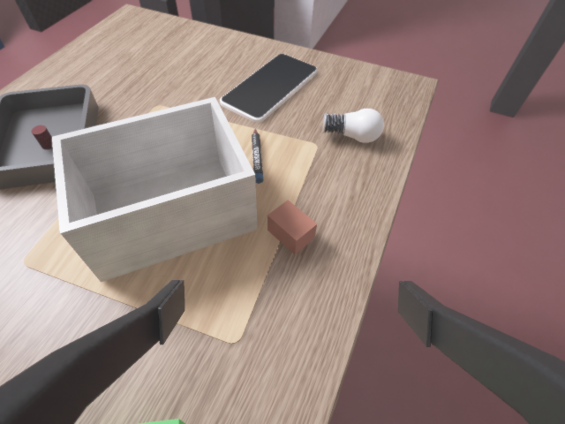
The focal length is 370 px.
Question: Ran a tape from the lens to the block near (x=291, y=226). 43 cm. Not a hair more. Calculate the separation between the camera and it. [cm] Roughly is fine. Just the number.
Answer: 43

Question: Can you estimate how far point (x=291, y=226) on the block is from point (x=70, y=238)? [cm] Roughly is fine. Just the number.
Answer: 23

